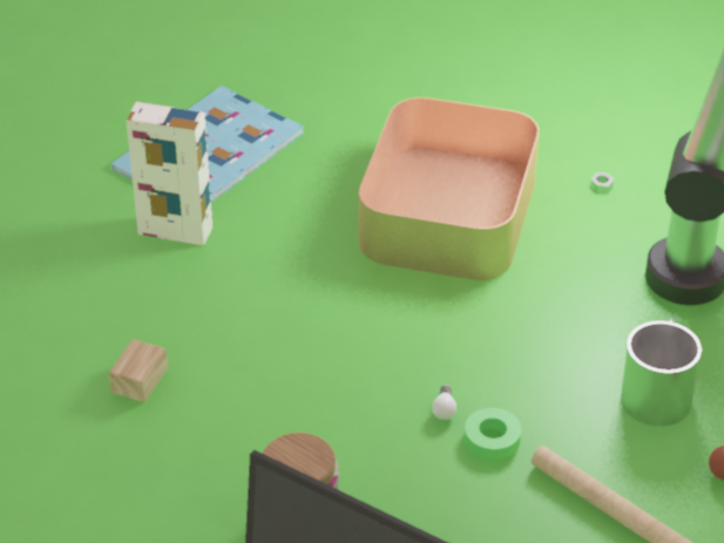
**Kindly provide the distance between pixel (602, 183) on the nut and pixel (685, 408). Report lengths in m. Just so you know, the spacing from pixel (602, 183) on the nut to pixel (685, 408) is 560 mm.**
The stated value is 0.56 m.

